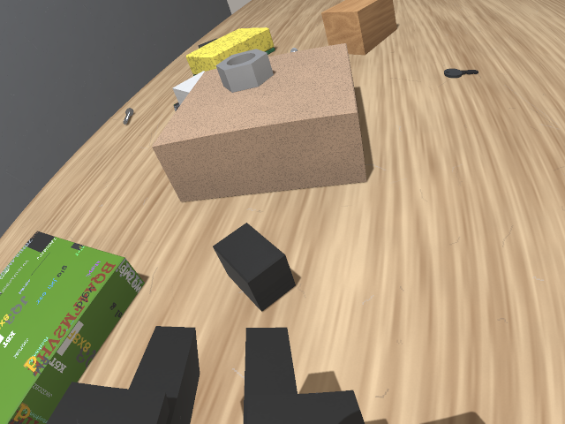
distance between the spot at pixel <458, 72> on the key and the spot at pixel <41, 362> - 428 mm
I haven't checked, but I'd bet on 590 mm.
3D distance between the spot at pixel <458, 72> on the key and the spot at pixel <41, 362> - 428 mm
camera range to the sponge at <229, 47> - 460 mm
